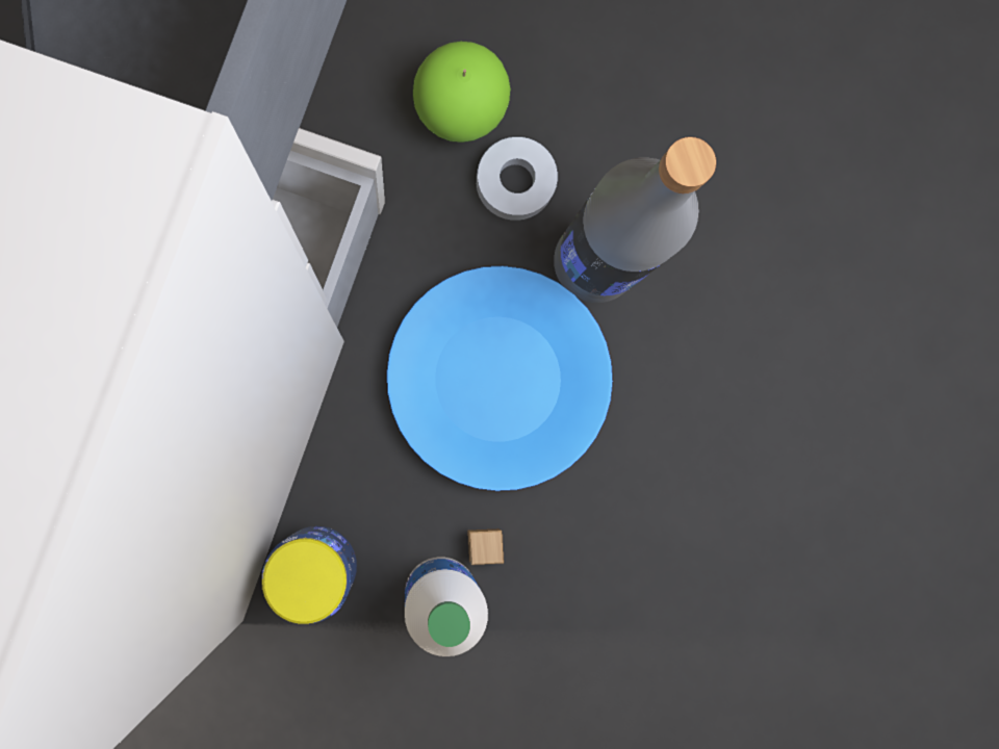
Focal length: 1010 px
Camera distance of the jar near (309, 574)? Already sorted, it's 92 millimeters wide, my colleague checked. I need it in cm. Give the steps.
Actual size = 9.2 cm (from the question)
Edges: (267, 556), (349, 591)
Apparent size = √((349 − 267)² + (591 − 556)²) = 89 px
Distance from the camera = focal length × actual size / apparent size = 1010 × 9.2 / 89 = 104.4 cm
